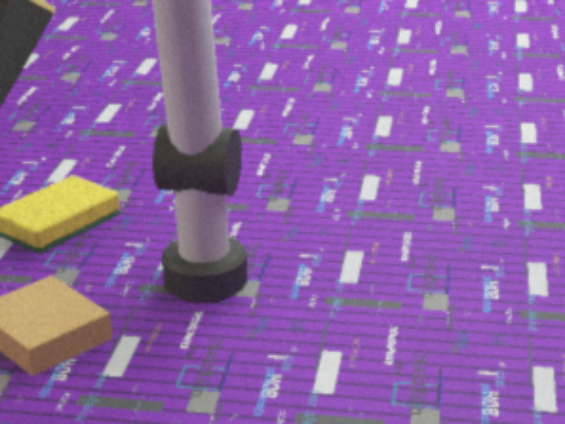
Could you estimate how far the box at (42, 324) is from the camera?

Its depth is about 92.6 cm.

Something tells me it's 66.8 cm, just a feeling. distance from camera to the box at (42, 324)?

It's about 92.6 cm away.

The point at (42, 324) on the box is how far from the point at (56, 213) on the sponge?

Around 20.5 cm.

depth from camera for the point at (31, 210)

The camera is 111.6 cm from the point at (31, 210).

